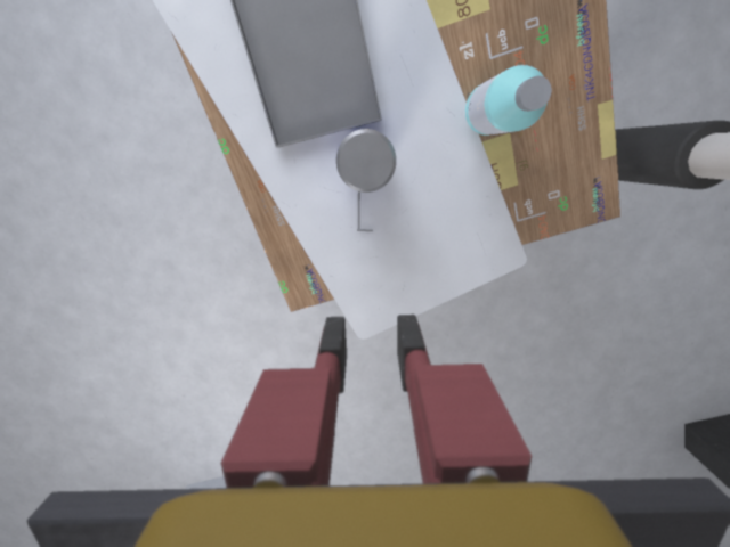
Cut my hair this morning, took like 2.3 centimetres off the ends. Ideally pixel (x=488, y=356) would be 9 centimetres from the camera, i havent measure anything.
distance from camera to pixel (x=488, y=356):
133 centimetres
